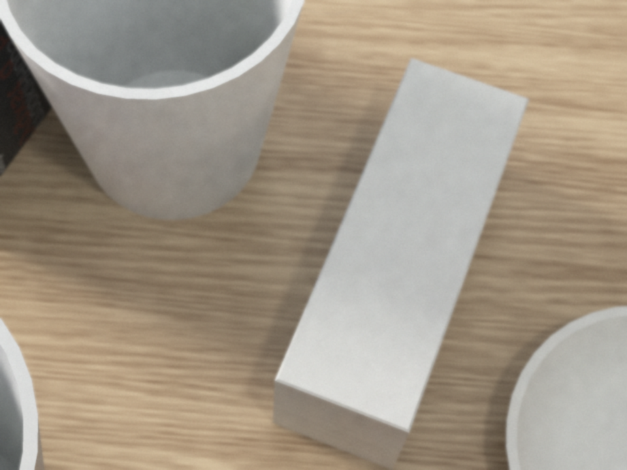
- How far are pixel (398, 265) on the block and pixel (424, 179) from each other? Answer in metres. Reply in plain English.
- The segment joining pixel (398, 265) on the block and pixel (424, 179) has a length of 0.029 m.
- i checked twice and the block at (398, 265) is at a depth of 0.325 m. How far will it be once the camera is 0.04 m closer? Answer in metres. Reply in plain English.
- Going by the figure you gave, it's 0.285 m.
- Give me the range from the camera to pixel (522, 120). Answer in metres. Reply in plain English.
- The camera sees pixel (522, 120) at a depth of 0.397 m.
